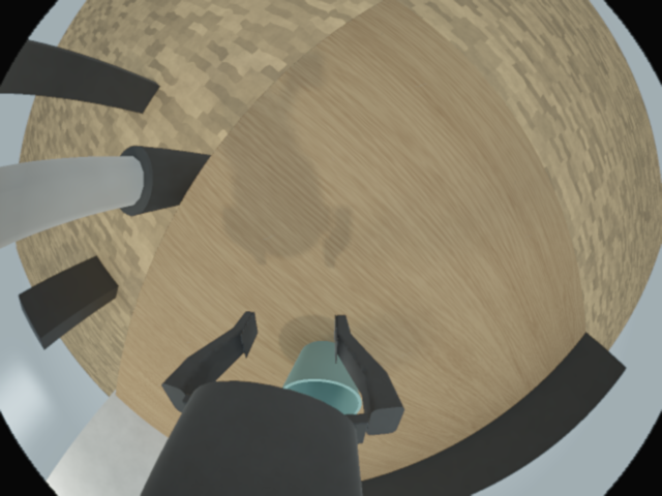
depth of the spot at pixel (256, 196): 21.9 centimetres
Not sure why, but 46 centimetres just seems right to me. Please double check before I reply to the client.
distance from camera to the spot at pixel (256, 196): 21.9 centimetres
